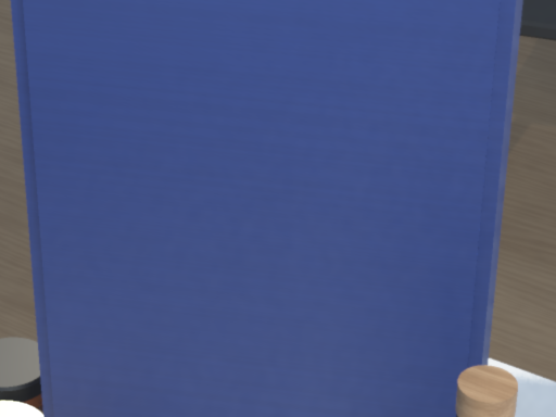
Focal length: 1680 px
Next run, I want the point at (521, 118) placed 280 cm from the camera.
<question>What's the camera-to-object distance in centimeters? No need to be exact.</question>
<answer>354 cm</answer>
